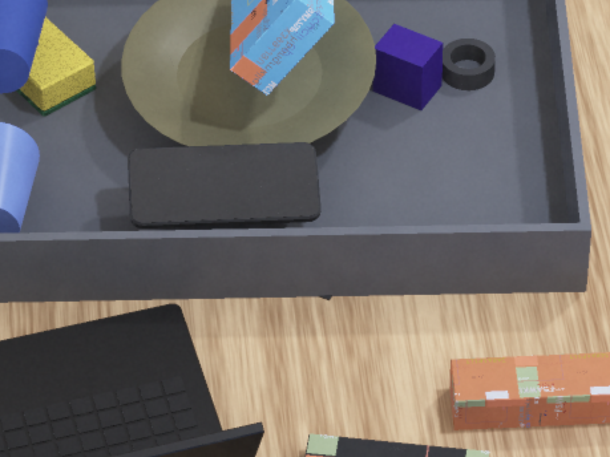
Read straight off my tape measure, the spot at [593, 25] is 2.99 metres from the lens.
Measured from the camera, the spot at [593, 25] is 2.99 metres away.
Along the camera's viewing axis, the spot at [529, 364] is 2.61 metres out.
